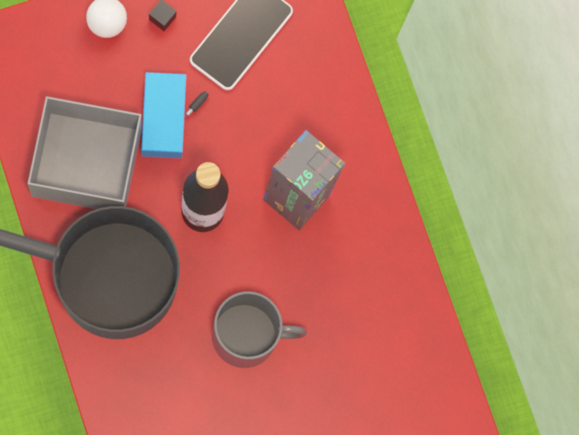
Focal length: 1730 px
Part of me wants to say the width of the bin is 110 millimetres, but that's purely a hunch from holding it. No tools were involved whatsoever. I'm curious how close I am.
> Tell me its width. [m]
0.14
